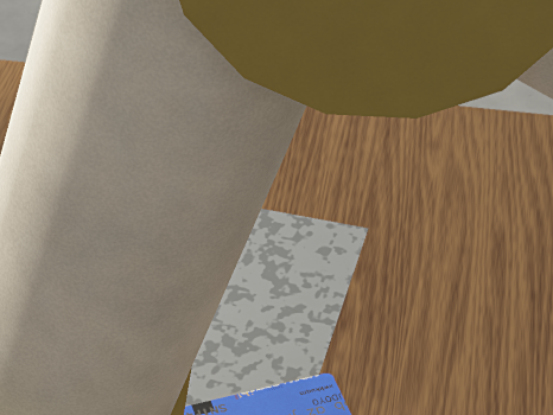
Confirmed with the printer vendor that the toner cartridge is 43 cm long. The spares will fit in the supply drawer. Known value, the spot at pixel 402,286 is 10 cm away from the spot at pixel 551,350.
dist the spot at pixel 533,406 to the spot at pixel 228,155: 45 cm.
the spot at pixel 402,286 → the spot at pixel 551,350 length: 10 cm.
